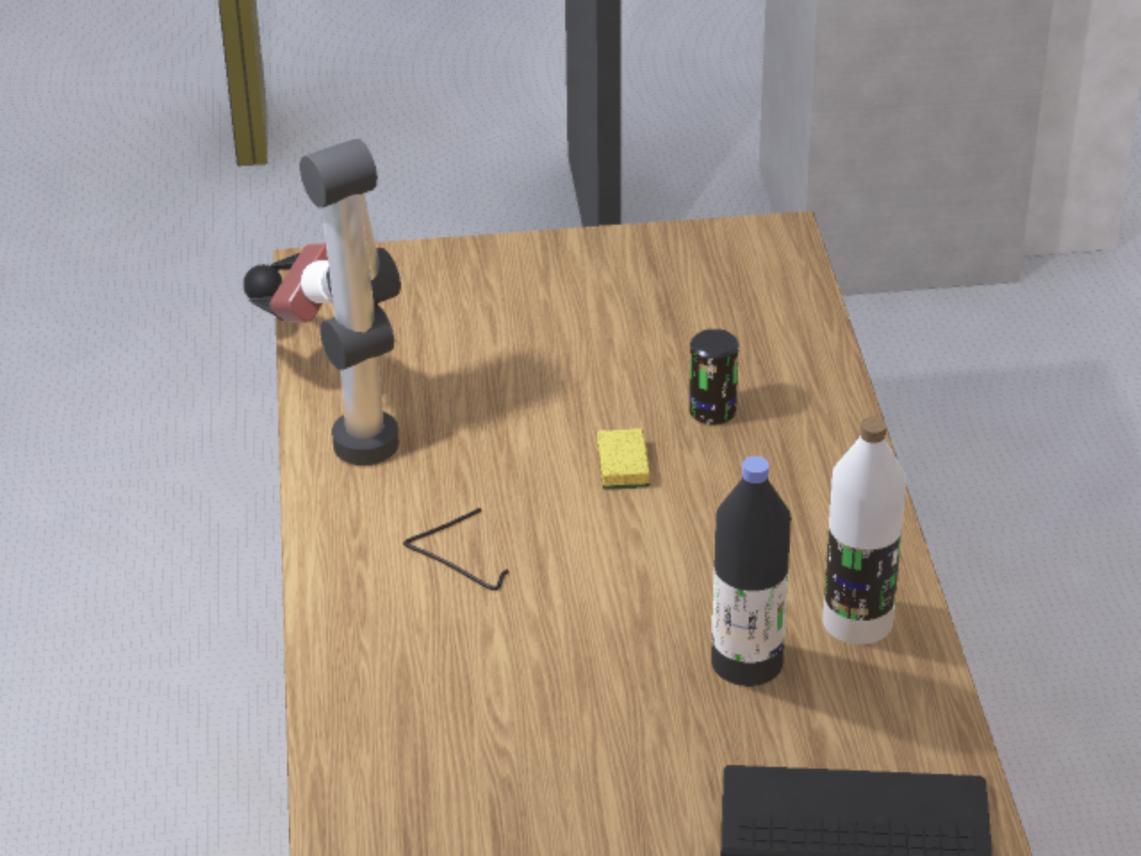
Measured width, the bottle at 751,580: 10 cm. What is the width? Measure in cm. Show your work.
Real size = 10.0 cm (from the question)
There's nothing to calculate: the width is 10.0 cm.
